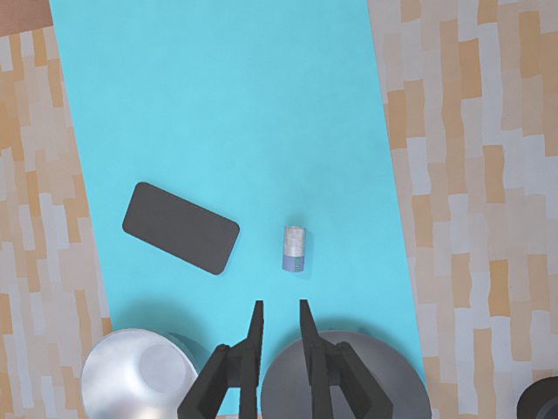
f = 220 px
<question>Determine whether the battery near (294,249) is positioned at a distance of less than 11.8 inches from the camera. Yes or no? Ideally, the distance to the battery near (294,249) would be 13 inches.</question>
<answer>Yes.</answer>
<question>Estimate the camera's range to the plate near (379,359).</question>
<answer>10.2 inches.</answer>
